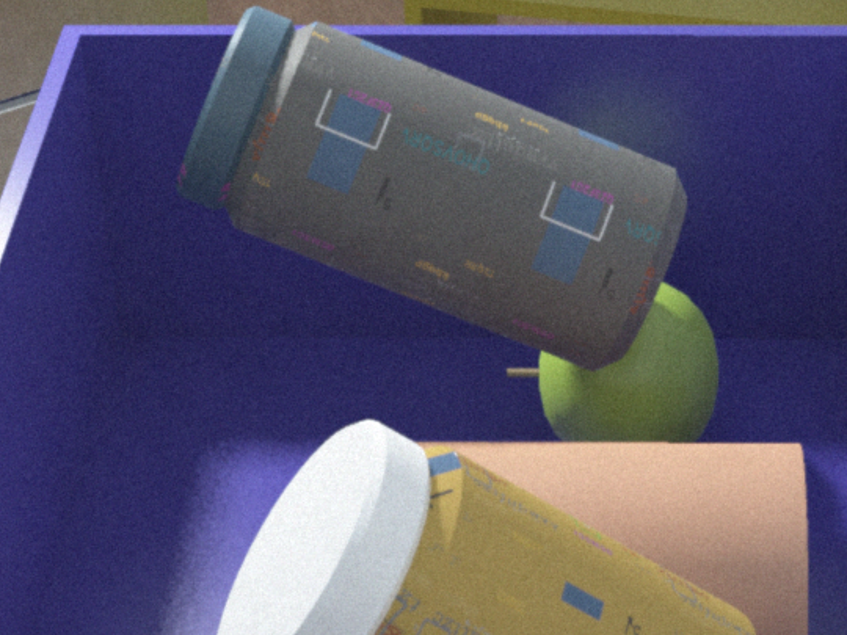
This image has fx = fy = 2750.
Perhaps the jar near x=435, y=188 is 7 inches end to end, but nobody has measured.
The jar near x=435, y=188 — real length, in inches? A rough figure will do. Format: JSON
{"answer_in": 5}

